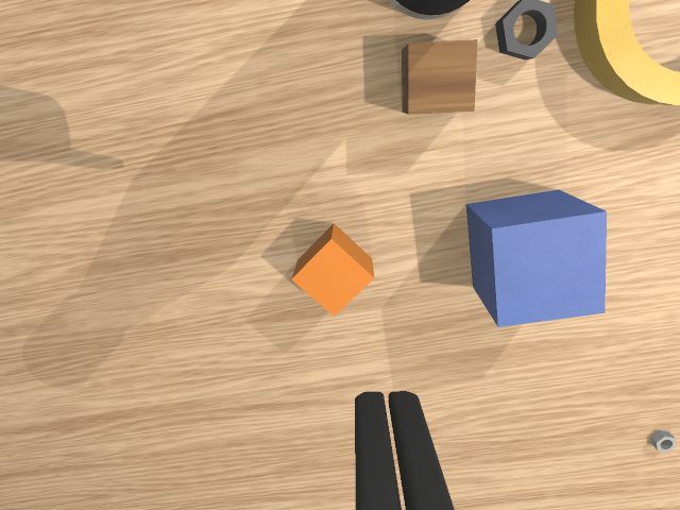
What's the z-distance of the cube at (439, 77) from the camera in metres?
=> approx. 0.226m
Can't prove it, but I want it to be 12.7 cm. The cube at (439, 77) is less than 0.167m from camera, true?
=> no
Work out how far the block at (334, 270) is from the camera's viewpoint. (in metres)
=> approx. 0.26m
